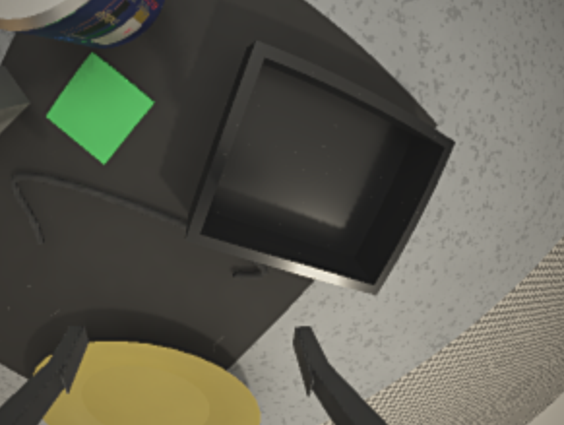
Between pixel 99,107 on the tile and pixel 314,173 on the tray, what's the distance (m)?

0.149 m

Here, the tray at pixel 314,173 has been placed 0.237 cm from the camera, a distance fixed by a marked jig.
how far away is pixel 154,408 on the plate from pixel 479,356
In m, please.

2.167 m

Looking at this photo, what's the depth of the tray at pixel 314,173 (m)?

Roughly 0.237 m. The 0.237 cm figure must have the wrong number or unit.

